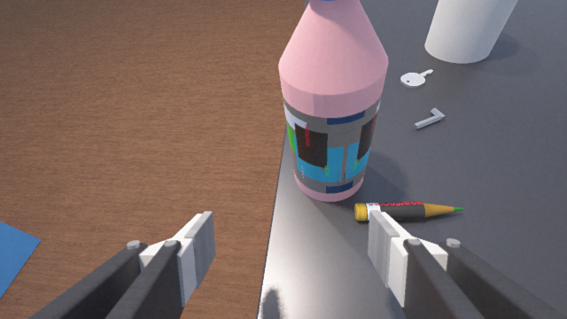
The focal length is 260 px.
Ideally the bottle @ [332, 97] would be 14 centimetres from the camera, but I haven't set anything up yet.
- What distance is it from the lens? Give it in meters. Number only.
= 0.15
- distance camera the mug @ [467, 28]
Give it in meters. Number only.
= 0.317
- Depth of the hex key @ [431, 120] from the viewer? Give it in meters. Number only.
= 0.286
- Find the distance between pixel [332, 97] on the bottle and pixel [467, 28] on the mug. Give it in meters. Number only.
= 0.285
